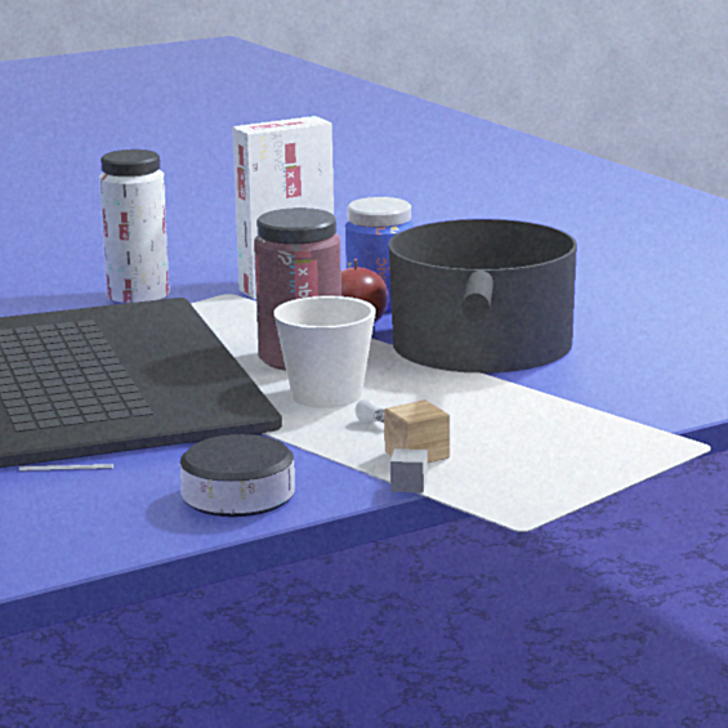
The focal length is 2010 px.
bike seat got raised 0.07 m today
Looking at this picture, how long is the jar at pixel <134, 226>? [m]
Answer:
roughly 0.15 m
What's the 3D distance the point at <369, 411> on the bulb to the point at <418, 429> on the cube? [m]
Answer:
roughly 0.09 m
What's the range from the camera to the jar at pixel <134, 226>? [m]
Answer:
roughly 1.93 m
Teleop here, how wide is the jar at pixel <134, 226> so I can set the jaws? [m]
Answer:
roughly 0.06 m
